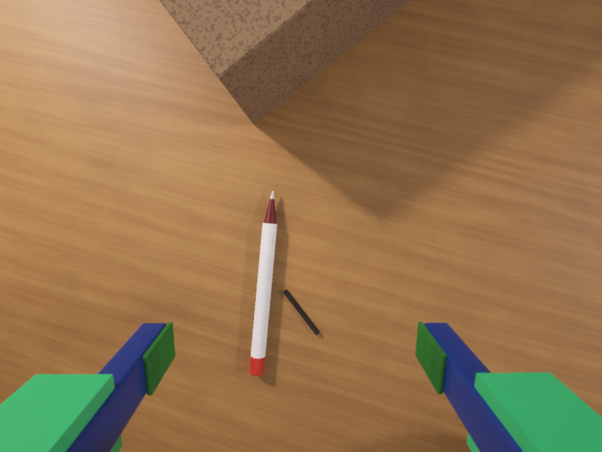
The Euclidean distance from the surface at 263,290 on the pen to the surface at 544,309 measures 6.6 in.
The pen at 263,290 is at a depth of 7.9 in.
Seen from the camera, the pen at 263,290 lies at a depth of 7.9 in.
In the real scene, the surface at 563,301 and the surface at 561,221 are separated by 1.9 in, point to point.
